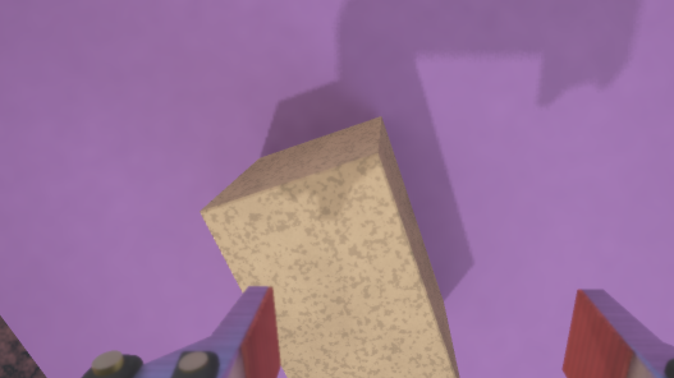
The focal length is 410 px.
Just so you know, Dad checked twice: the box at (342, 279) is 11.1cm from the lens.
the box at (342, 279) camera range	11.1cm
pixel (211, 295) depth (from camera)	18.4cm
